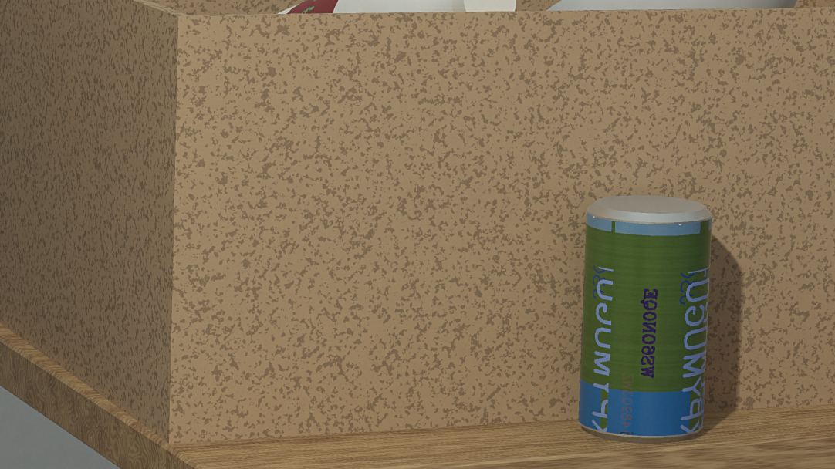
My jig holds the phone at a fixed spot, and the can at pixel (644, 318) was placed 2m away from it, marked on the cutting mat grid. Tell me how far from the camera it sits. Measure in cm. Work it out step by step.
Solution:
Depth ≈ 200.0 cm (given)
So the depth is 200.0 cm.
